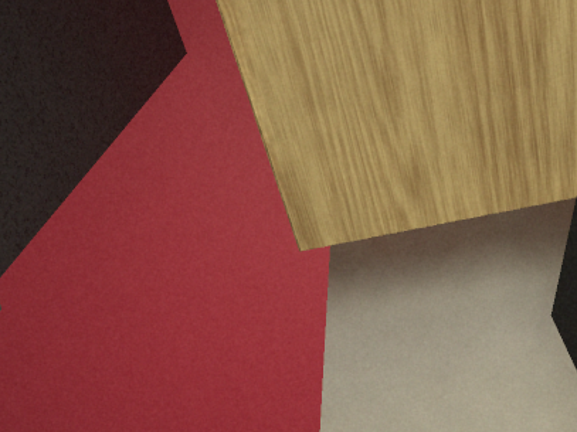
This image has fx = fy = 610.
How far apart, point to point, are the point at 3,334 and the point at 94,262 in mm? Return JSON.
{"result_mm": 348}
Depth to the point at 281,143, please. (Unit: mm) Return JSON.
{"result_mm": 409}
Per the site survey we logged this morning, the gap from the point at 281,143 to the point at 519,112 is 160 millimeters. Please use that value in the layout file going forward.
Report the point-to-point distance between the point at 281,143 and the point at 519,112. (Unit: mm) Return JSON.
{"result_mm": 160}
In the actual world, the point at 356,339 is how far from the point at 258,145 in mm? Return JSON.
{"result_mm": 799}
